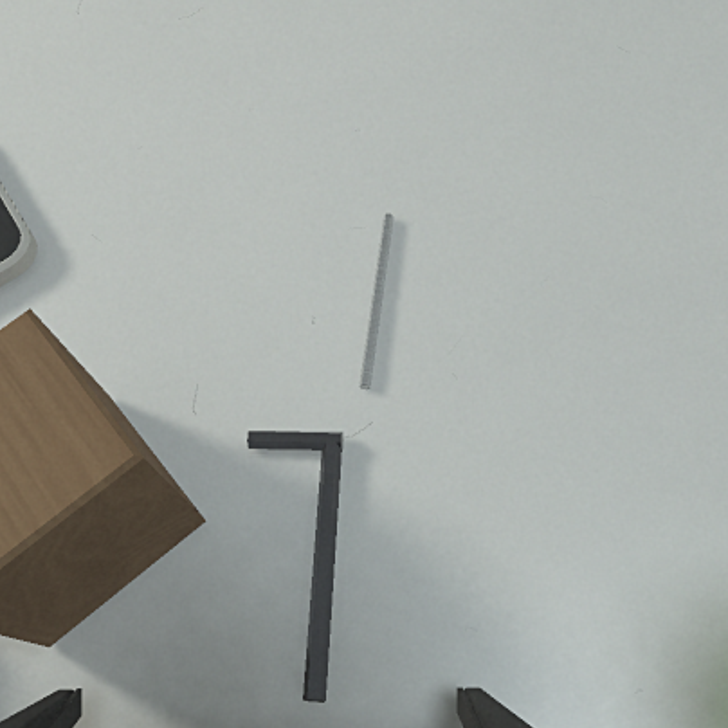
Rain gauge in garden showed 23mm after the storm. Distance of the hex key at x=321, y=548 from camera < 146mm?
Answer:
no
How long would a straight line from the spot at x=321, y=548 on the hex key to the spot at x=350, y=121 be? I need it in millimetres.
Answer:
143
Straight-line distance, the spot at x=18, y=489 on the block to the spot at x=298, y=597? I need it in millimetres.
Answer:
70
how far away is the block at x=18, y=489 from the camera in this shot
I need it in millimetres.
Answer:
140
